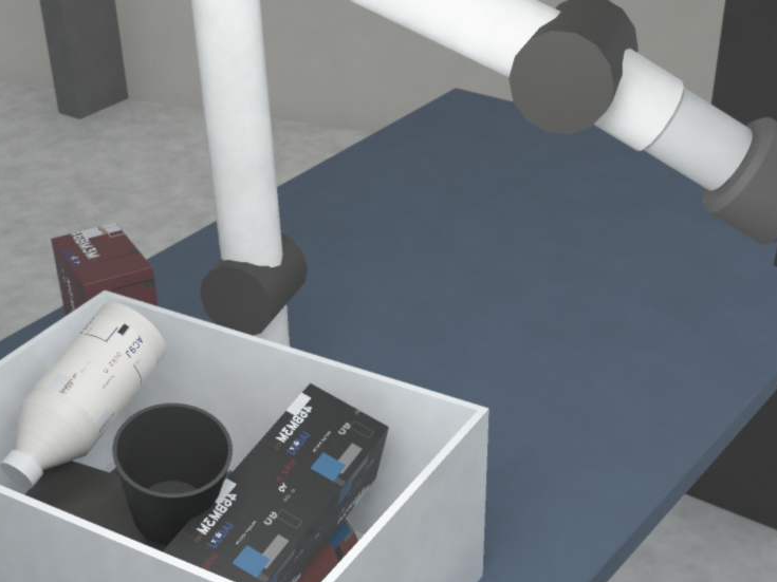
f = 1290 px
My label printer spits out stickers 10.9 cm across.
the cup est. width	8.9 cm
